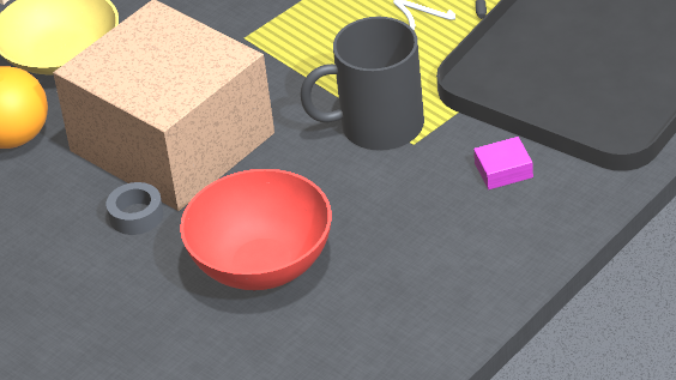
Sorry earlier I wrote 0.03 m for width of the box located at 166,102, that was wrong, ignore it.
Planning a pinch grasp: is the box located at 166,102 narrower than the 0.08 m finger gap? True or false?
false
